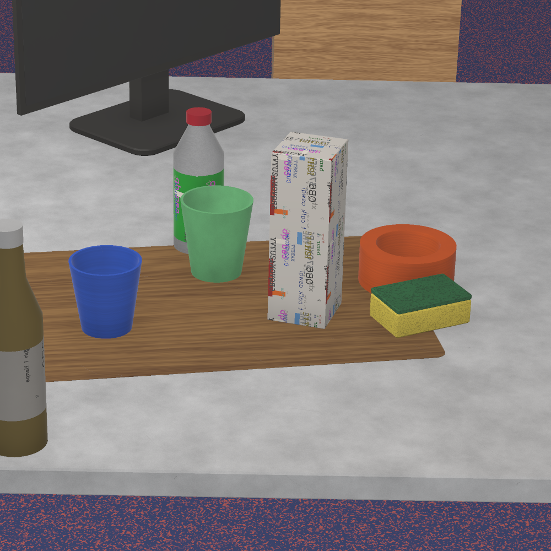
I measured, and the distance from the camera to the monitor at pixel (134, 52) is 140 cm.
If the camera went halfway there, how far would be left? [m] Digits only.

0.7

